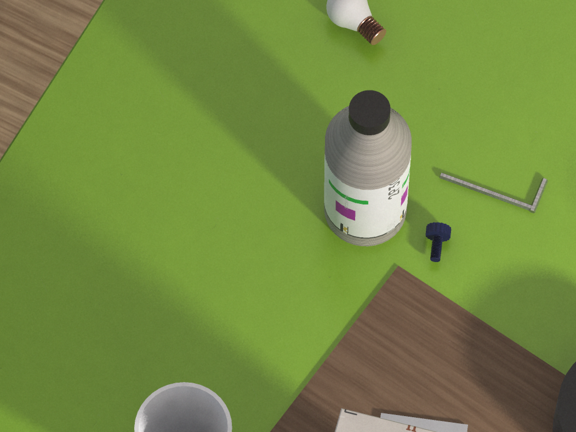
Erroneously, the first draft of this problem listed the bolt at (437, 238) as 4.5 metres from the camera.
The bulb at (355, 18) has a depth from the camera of 2.24 metres.
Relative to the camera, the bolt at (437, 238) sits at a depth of 2.17 metres.
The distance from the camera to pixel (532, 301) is 2.17 metres.
